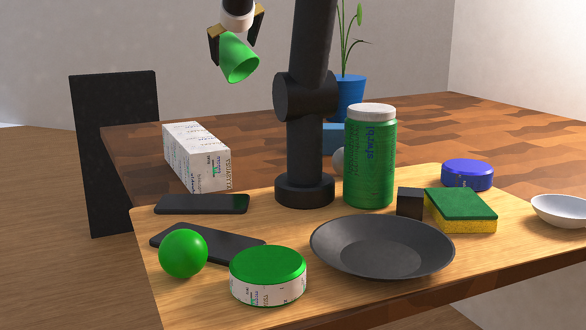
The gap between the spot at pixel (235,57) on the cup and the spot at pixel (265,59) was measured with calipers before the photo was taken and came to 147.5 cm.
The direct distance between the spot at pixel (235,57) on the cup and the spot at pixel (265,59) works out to 147.5 cm.
